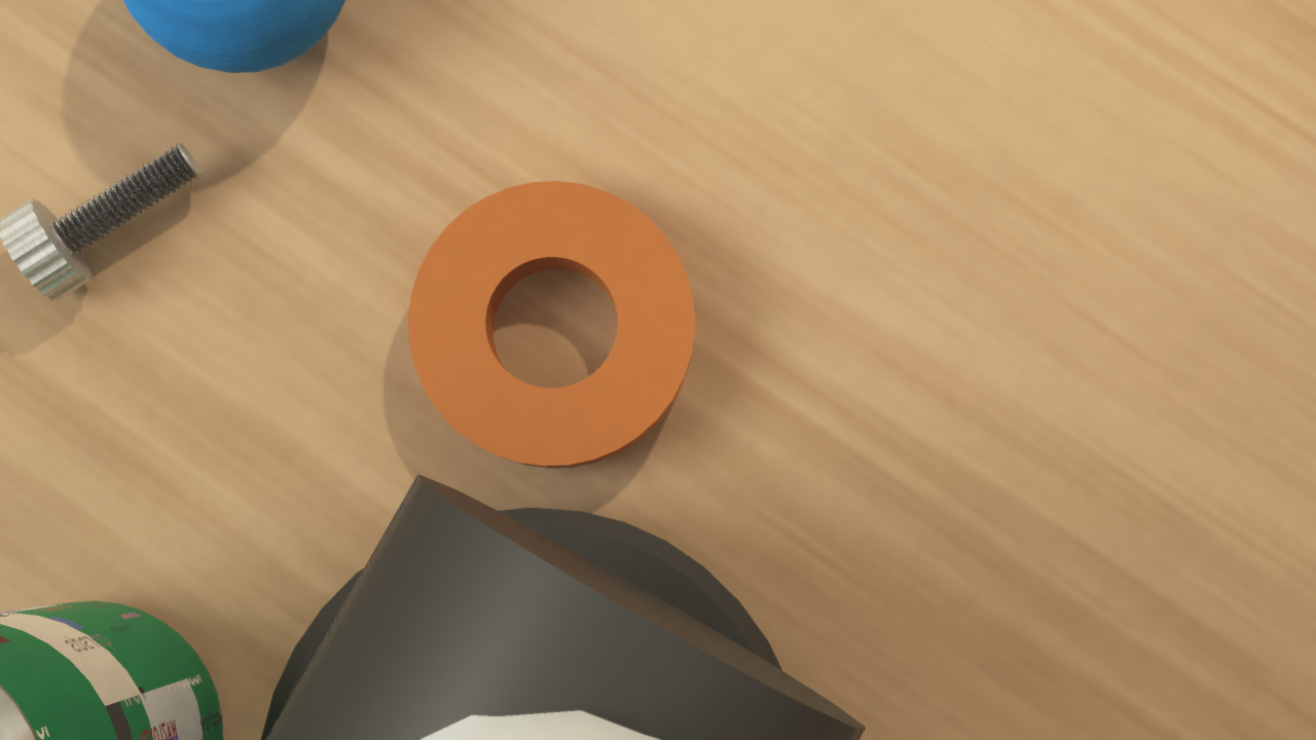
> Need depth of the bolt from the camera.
400 mm
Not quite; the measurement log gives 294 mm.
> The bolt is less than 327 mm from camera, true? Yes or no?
yes
